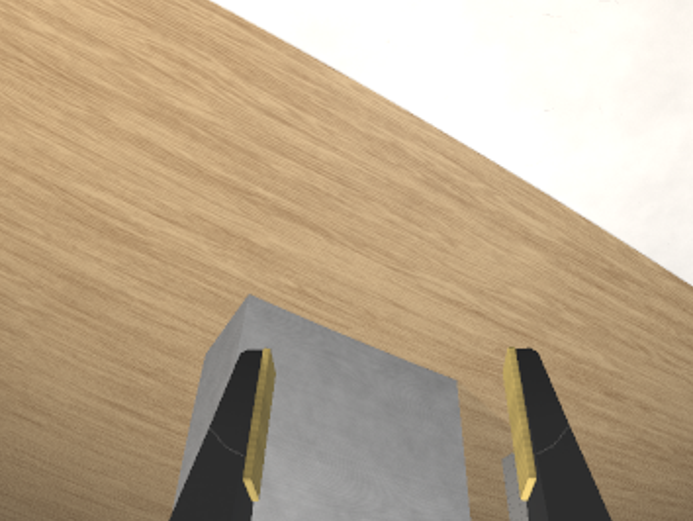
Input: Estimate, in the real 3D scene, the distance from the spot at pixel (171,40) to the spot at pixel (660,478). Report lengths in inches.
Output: about 83 in
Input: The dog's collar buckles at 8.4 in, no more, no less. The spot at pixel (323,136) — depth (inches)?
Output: about 44.8 in
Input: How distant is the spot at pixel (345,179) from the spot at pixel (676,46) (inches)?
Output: about 34.2 in
